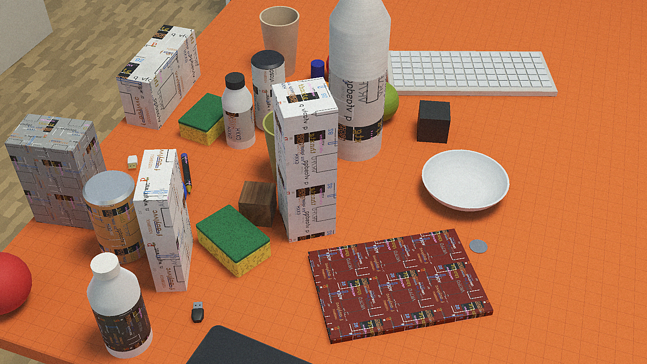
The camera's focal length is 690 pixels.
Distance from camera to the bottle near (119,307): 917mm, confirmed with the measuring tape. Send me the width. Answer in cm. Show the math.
Depth ≈ 91.7 cm (from the question)
Endpoints: (93, 313), (142, 297)
Span in pixels = sqrt((142 - 93)^2 + (313 - 297)^2) = 52 px
True span = depth * span in pixels / focal length = 91.7 * 52 / 690 = 6.9 cm
